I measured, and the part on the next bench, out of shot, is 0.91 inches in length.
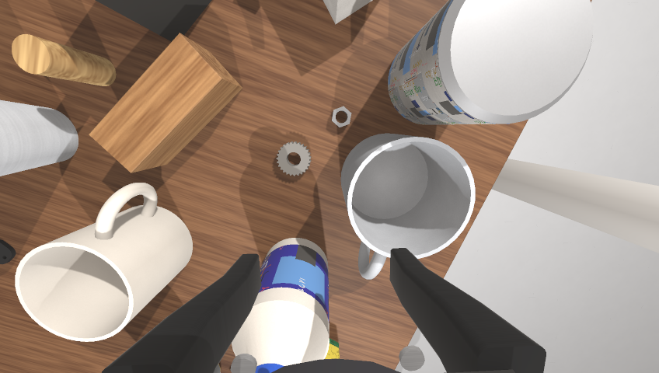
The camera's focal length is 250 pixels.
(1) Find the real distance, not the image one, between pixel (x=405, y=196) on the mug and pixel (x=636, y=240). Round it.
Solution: 15 inches
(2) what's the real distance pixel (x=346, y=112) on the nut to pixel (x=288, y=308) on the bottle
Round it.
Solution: 6 inches
